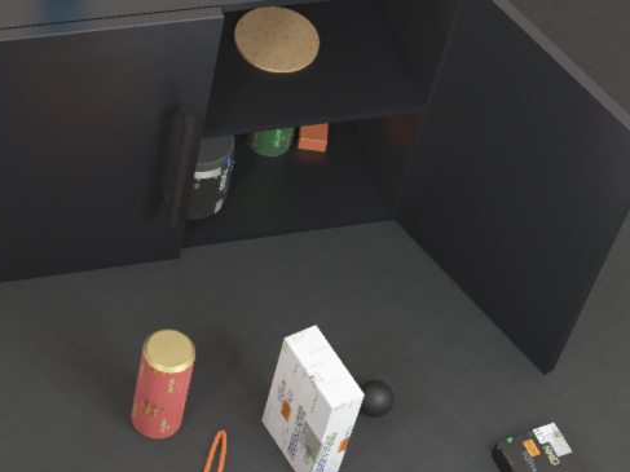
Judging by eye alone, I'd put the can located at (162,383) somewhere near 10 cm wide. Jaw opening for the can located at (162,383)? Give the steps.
Distance from the camera ≈ 206.5 cm
Opposite edges: (137, 379), (188, 388)
Apparent span = √((188 - 137)² + (388 - 379)²) = 52 px
Focal length ≈ 2040 px
Actual span = distance from the camera · apparent span / focal length = 206.5 · 52 / 2040 = 5.3 cm
